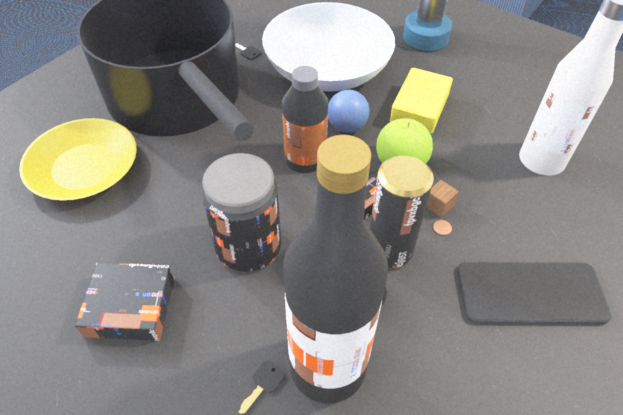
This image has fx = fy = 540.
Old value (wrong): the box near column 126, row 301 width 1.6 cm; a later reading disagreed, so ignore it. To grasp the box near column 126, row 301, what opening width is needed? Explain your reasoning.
Distance from the camera ≈ 55.6 cm
Edges: (83, 299), (168, 303)
Size in the image = √((168 - 83)² + (303 - 299)²) = 85 px
True size = distance from the camera × size in the image / focal length = 55.6 × 85 / 540 = 8.8 cm
